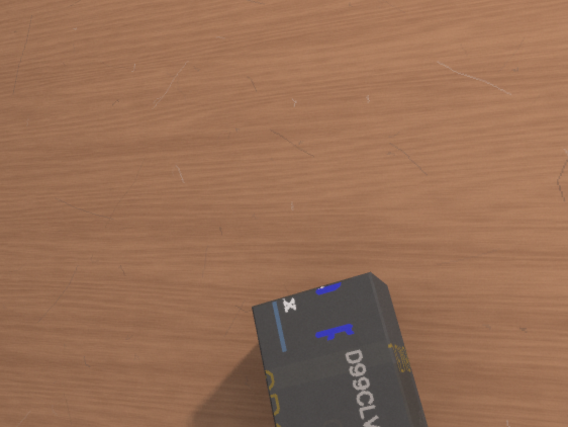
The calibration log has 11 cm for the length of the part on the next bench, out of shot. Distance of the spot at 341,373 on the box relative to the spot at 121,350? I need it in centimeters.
Around 11.5 cm.

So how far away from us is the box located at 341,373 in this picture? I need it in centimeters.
Around 17.6 cm.

